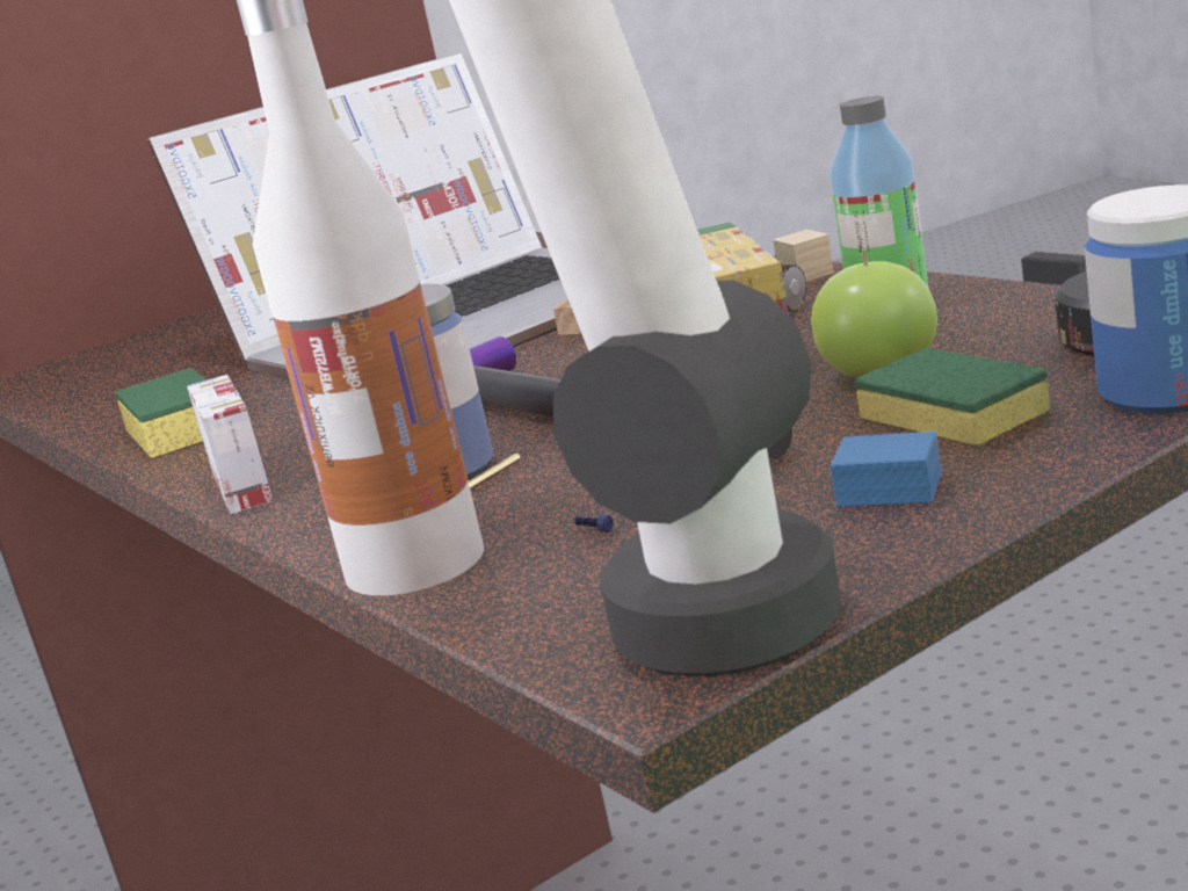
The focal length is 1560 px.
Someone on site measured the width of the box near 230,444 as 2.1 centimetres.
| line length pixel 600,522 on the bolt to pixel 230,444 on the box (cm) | 19.2 |
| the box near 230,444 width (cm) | 2.1 |
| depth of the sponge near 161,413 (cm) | 79.8 |
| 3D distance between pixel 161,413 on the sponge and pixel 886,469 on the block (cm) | 40.3 |
